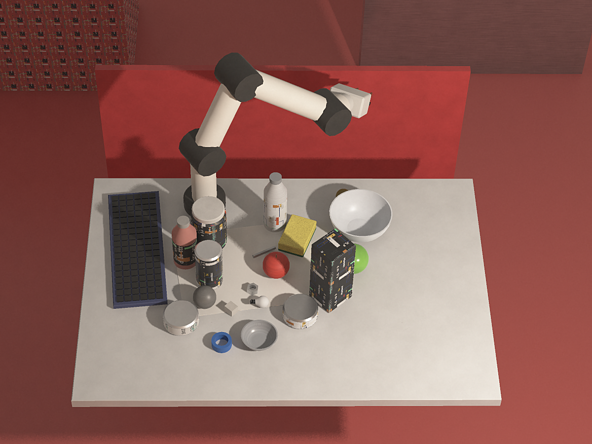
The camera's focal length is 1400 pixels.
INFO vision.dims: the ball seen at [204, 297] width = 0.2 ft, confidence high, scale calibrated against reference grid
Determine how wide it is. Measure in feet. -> 0.2
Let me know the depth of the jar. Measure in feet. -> 12.2
